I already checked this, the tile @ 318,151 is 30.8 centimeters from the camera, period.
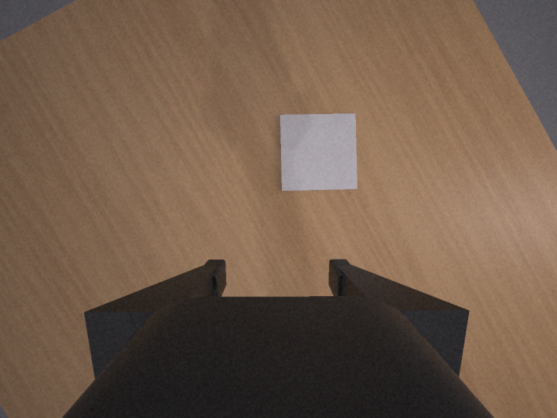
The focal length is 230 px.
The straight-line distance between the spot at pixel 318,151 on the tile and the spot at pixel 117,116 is 27.5 centimeters.
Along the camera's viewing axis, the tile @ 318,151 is 30.8 centimeters out.
